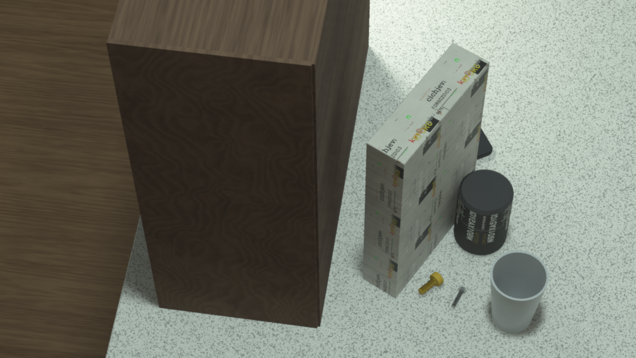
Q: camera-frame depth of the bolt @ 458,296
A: 2 m.
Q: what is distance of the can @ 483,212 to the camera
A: 1.96 m.
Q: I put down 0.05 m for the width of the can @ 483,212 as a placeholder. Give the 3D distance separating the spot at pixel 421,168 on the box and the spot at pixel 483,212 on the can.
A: 0.18 m.
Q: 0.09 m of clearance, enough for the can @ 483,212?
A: Yes.
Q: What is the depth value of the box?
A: 1.81 m.
